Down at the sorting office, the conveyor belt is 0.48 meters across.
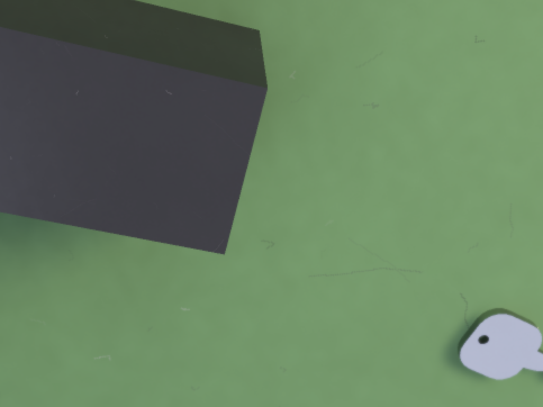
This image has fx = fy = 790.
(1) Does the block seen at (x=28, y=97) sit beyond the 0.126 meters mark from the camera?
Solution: Yes.
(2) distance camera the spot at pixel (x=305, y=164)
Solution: 0.245 meters.
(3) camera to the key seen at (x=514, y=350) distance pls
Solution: 0.278 meters.
